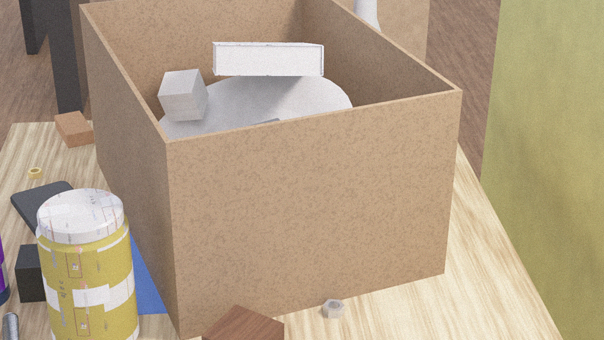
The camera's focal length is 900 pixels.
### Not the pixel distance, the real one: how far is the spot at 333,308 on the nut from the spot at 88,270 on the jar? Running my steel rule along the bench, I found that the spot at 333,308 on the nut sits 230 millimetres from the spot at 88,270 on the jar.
230 millimetres

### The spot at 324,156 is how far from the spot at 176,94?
248 millimetres

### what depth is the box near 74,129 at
1120 millimetres

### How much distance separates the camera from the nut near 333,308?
826 millimetres

